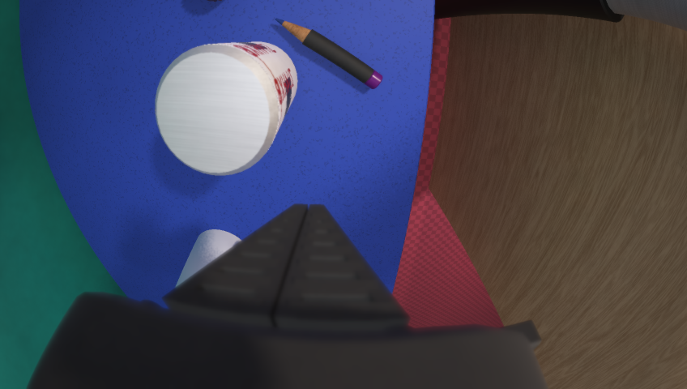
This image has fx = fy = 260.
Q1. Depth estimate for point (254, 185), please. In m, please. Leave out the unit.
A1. 0.27

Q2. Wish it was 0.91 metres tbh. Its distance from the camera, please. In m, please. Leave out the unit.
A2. 0.27

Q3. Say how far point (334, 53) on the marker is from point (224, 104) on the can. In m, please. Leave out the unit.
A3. 0.11

